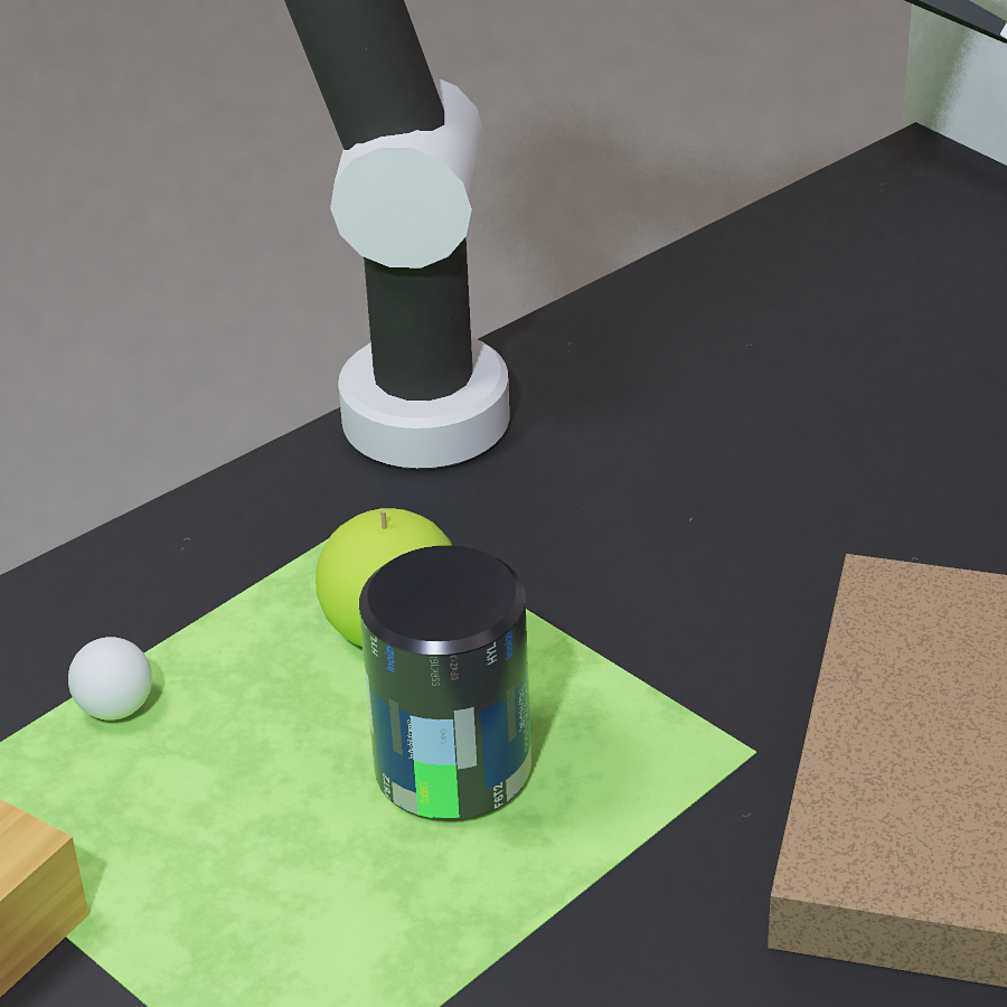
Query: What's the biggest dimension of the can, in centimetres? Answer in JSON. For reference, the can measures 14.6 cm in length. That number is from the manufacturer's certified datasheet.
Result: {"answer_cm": 14.6}
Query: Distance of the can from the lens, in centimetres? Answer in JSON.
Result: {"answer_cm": 117.8}
